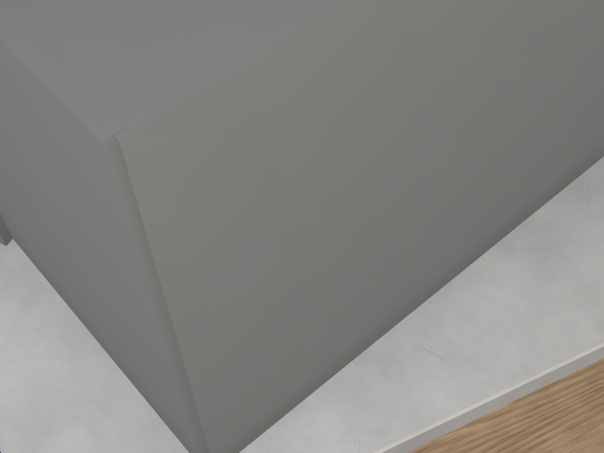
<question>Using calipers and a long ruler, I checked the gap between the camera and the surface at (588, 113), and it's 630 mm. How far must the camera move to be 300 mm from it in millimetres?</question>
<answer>330 mm</answer>
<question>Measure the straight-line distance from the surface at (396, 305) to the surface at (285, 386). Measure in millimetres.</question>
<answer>Roughly 98 mm</answer>
